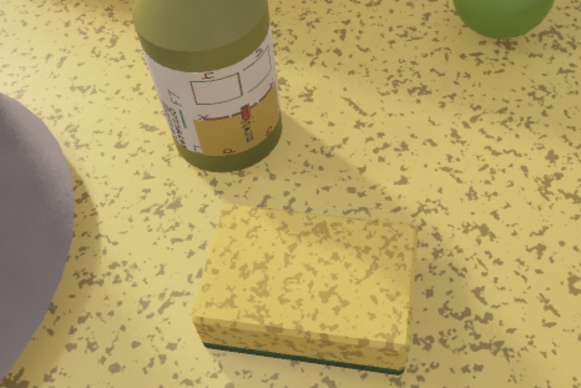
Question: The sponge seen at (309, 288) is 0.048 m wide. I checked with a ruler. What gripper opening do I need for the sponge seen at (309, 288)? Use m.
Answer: 0.048

